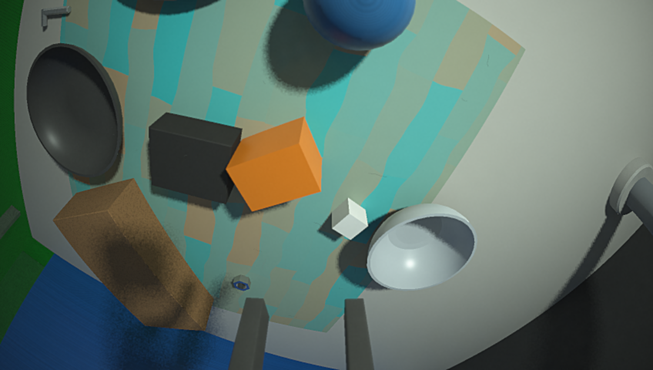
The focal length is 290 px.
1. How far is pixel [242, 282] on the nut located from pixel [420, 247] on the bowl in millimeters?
Roughly 215 mm.
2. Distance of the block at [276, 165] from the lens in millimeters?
Roughly 198 mm.
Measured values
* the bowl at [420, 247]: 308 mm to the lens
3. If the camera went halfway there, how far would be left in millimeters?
154 mm.
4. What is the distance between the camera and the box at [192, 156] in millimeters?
Roughly 211 mm.
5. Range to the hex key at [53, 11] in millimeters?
Roughly 150 mm.
